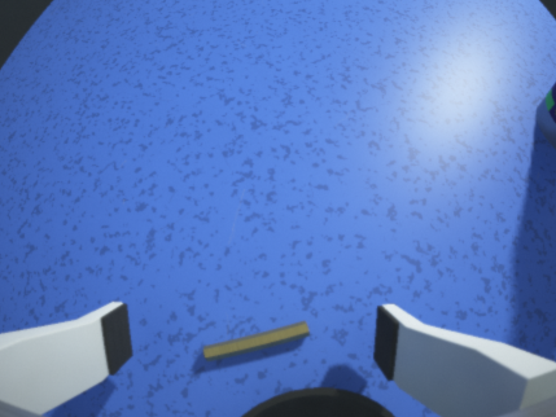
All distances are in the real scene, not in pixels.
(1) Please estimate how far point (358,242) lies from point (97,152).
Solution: 16 cm
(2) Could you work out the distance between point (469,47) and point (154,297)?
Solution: 28.3 cm
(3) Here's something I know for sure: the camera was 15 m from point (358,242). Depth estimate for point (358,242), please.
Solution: It looks closer to 15.2 cm, so I'd double-check that 15 m.
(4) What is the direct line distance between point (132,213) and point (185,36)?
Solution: 14.8 cm
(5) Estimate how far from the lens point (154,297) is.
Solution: 14.4 cm
